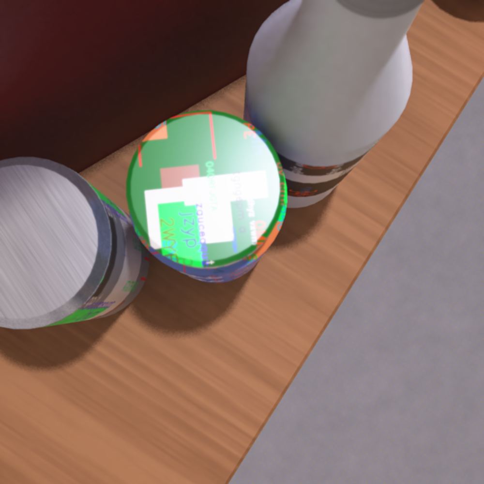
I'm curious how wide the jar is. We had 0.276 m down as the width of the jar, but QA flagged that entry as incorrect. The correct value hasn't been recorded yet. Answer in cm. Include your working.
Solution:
Distance ≈ 22.6 cm
Opposite edges: (134, 153), (278, 232)
Span in the image = √((278 - 134)² + (232 - 153)²) = 164 px
Focal length ≈ 630 px
Actual span = distance × span in the image / focal length = 22.6 × 164 / 630 = 5.9 cm
